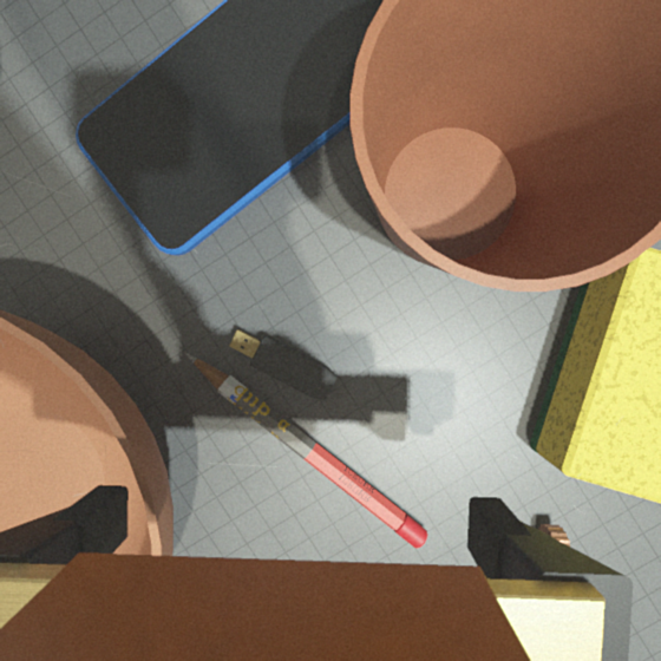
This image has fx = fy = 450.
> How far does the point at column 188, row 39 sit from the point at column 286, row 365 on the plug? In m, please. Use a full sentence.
The vector from the point at column 286, row 365 on the plug to the point at column 188, row 39 has a length of 0.147 m.
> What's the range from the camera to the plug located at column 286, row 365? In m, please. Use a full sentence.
The camera is separated from the plug located at column 286, row 365 by 0.197 m.
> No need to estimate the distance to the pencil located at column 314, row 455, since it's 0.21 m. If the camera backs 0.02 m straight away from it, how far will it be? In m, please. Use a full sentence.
It works out to 0.23 m.
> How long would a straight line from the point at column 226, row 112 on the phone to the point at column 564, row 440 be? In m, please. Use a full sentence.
In the real scene, the point at column 226, row 112 on the phone and the point at column 564, row 440 are separated by 0.205 m, point to point.
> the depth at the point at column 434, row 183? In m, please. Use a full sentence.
The point at column 434, row 183 is at a depth of 0.207 m.
